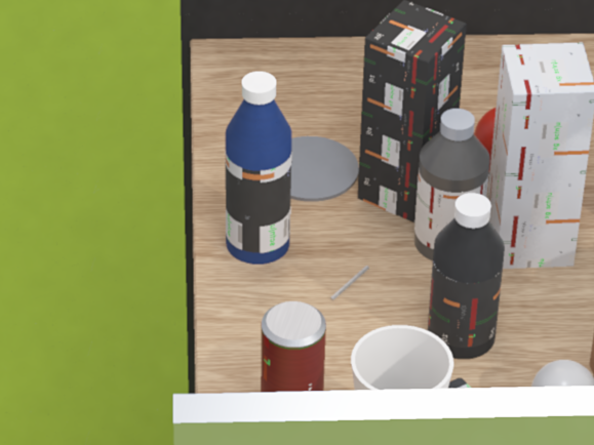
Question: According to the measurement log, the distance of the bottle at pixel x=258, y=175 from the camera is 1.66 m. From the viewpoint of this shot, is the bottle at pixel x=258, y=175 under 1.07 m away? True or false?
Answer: false

